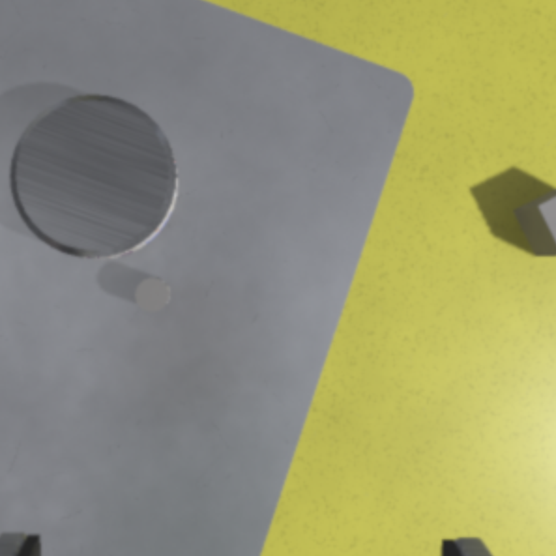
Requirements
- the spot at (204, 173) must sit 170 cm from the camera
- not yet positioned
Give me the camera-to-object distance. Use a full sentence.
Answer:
The spot at (204, 173) sits 39 cm from the camera.
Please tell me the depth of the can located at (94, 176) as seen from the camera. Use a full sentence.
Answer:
The can located at (94, 176) is at a depth of 34.8 cm.
